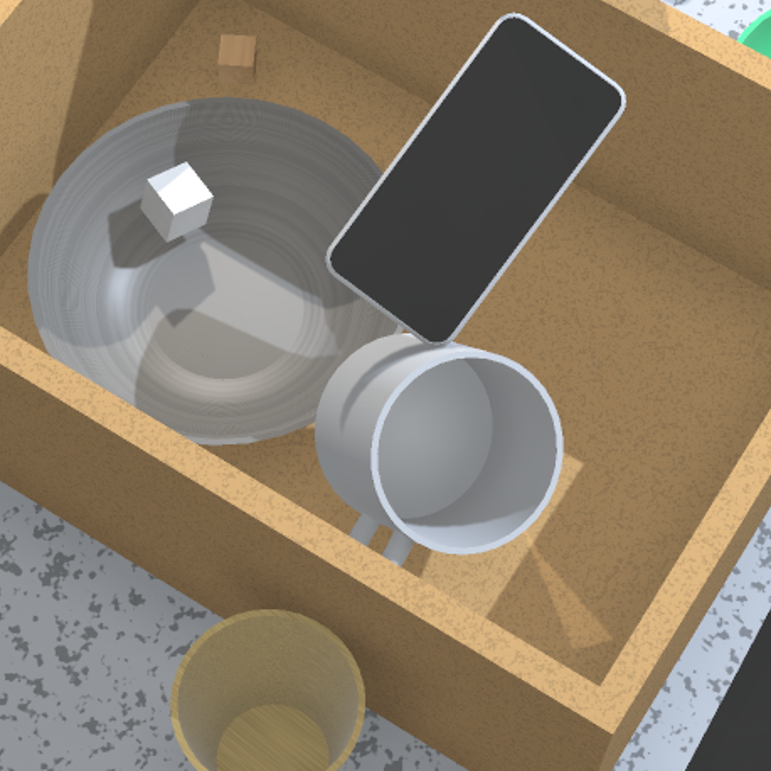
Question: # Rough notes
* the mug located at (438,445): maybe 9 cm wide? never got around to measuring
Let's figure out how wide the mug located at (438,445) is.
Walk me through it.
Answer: Distance ≈ 108.4 cm
Edge pixels: (320, 463), (559, 422)
Size in pixels = √((559 − 320)² + (463 − 422)²) = 242 px
Focal length ≈ 2420 px
Physical size = distance × size in pixels ÷ focal length = 108.4 × 242 ÷ 2420 = 10.8 cm
